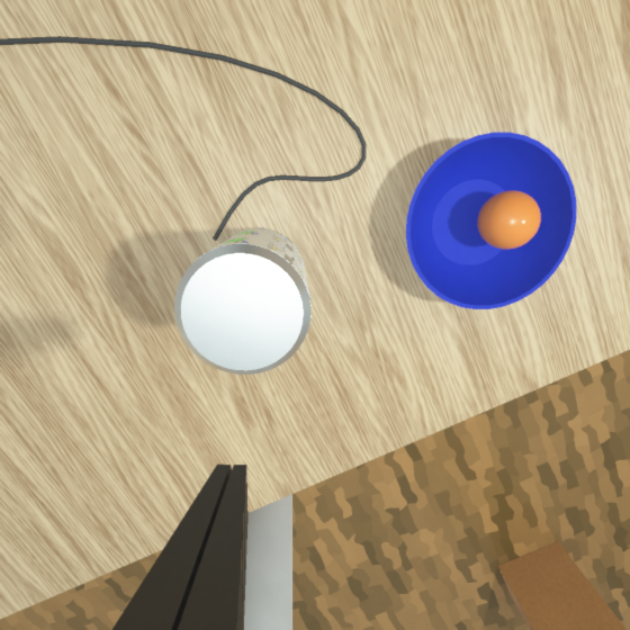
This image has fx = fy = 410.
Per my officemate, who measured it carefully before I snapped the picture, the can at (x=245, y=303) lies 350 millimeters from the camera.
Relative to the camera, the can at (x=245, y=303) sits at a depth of 350 millimeters.
